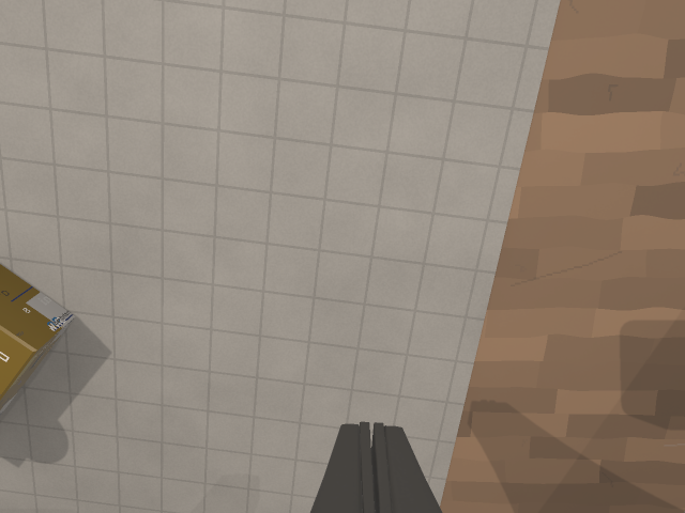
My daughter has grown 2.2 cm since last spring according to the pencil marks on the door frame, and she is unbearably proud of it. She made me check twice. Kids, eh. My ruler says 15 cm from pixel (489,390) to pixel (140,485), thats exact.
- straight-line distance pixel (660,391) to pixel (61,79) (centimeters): 24
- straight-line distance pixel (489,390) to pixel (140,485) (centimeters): 15
